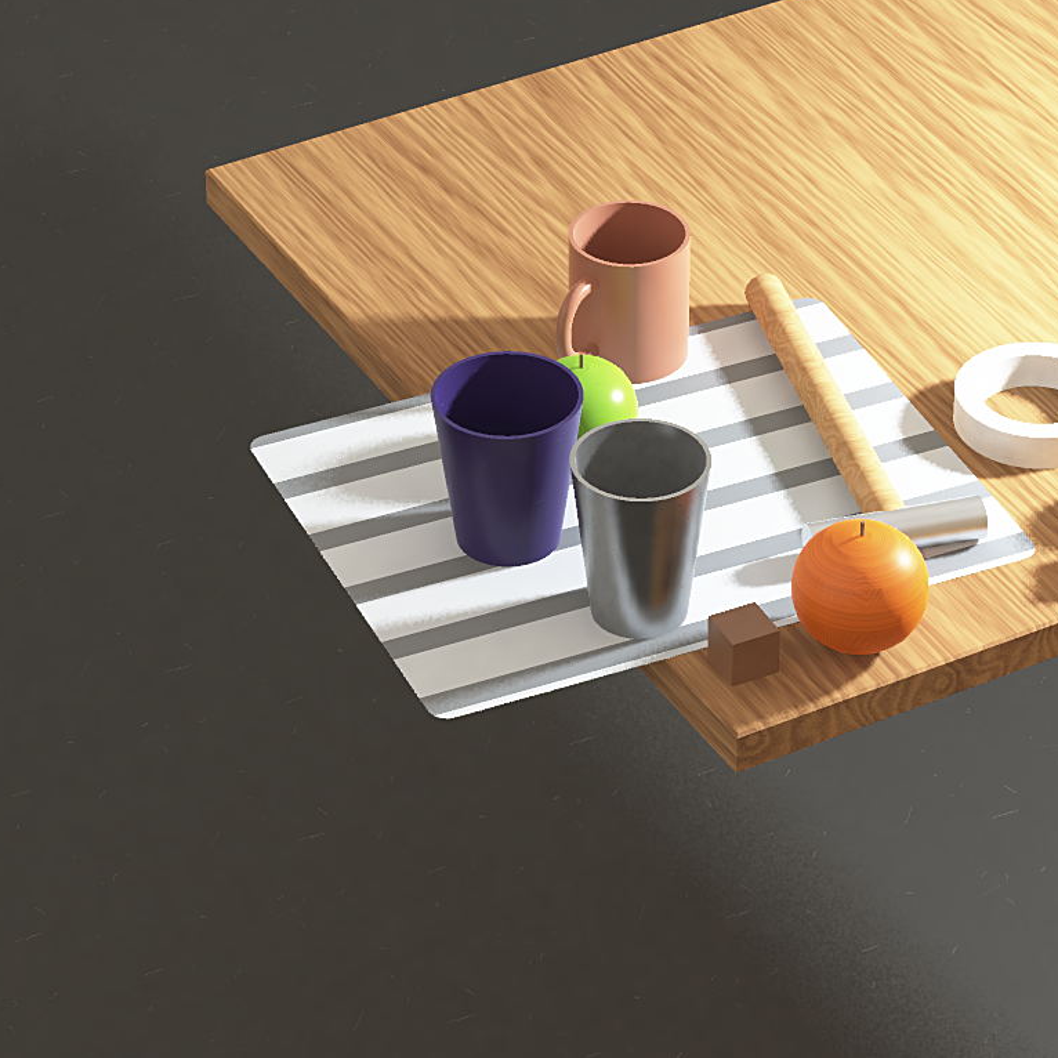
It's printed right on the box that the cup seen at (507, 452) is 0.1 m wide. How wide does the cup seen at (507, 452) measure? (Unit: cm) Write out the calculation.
Physical size ~ 10.0 cm (your figure)
So the width is 10.0 cm.
